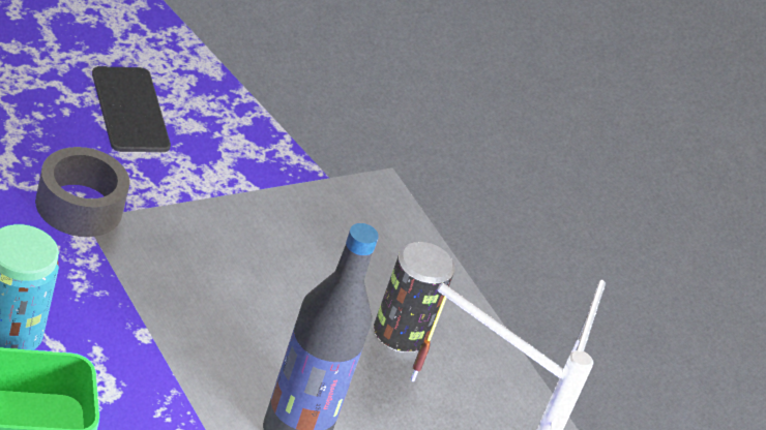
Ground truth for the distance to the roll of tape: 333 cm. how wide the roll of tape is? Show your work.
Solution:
Distance from the camera = 333.0 cm (given)
Opposite edges: (38, 182), (125, 201)
Span in the image = √((125 − 38)² + (201 − 182)²) = 89 px
Focal length ≈ 2320 px
Actual span = distance from the camera × span in the image / focal length = 333.0 × 89 / 2320 = 12.8 cm
